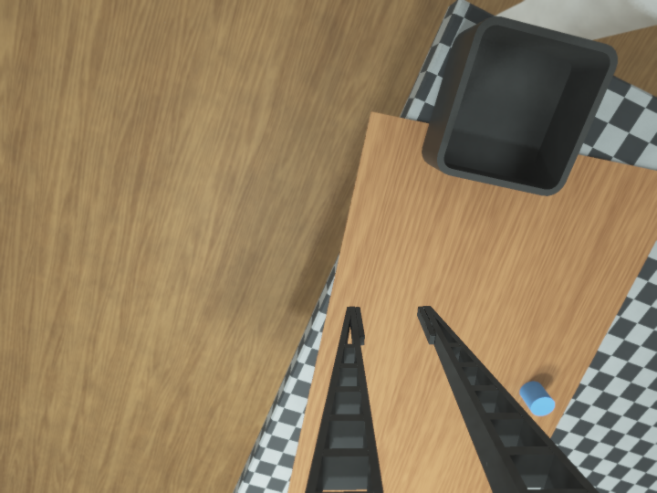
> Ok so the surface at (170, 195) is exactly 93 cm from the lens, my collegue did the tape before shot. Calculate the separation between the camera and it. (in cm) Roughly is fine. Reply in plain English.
93 cm, as you mentioned.
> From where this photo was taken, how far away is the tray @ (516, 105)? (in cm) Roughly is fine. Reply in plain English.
It's 27 cm away.
